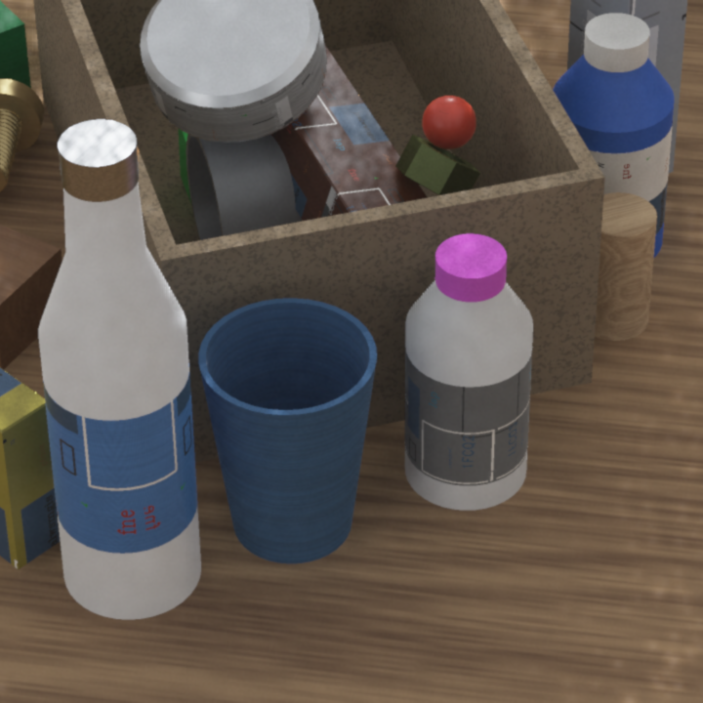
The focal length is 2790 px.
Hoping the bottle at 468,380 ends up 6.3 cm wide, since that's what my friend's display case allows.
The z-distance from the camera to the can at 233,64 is 129 cm.
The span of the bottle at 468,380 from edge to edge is 5.4 cm.
